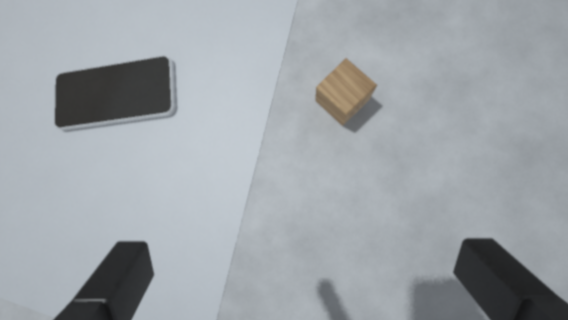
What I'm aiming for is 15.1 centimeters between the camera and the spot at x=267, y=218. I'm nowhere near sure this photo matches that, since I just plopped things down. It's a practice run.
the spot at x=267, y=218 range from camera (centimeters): 29.2
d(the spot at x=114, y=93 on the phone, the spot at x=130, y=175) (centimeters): 9.6
